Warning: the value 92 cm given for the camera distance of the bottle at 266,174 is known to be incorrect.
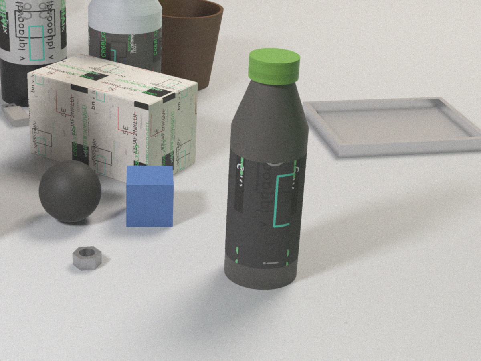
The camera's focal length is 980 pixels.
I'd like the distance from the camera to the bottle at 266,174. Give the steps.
True size ≈ 4.6 cm
Edges: (228, 166), (305, 171)
Size in pixels = √((305 − 228)² + (171 − 166)²) = 77 px
Distance from the camera = focal length × true size ÷ size in pixels = 980 × 4.6 ÷ 77 = 58.5 cm
